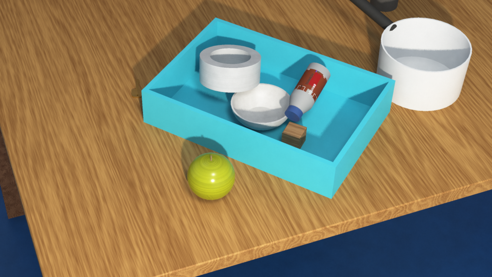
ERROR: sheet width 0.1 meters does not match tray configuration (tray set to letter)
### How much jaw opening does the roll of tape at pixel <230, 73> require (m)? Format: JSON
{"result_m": 0.11}

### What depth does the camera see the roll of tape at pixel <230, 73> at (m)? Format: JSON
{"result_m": 1.58}

